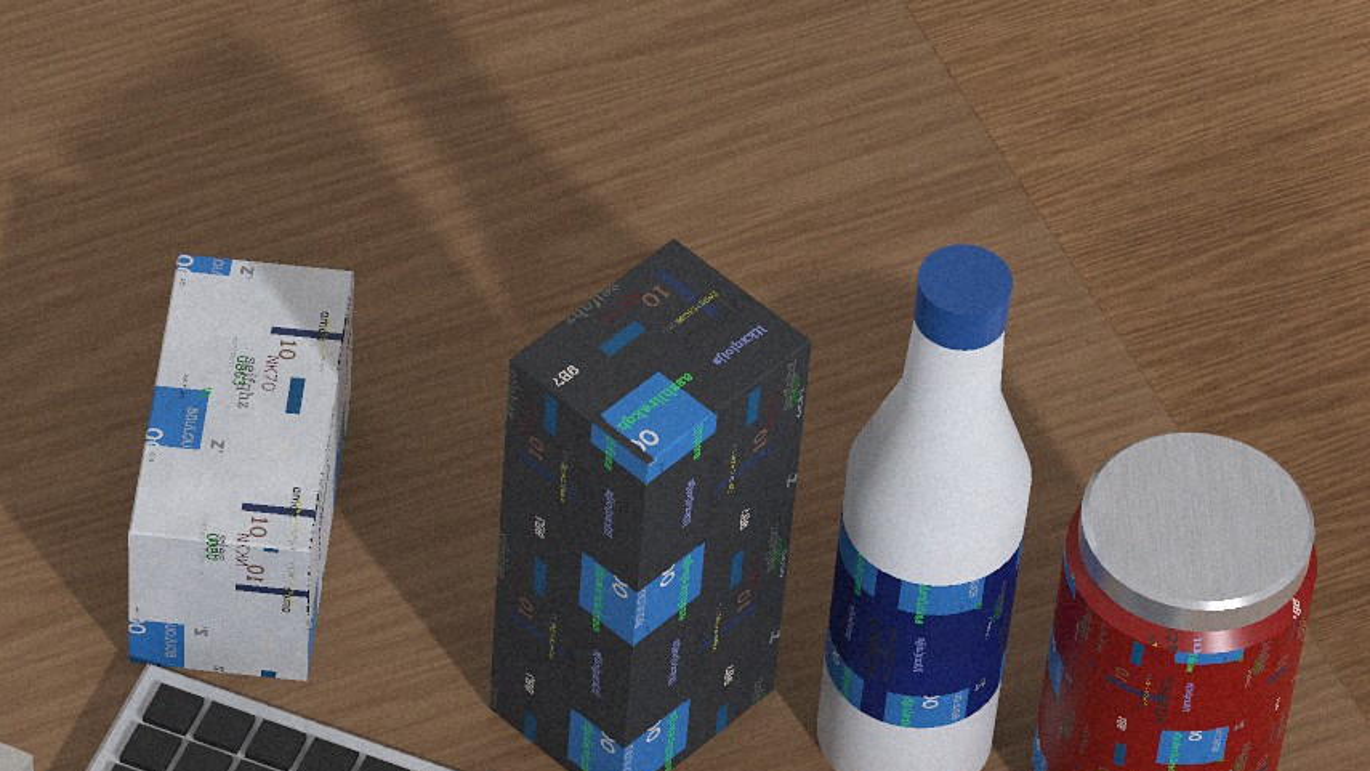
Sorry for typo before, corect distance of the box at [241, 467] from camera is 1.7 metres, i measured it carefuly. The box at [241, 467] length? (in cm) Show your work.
Depth ~ 170.0 cm (your figure)
Edges: (207, 671), (270, 264)
Size in the image = sqrt((270 - 207)**2 + (671 - 264)**2) = 412 px
Focal length ~ 6870 px
Actual size = depth * size in the image / focal length = 170.0 * 412 / 6870 = 10.2 cm
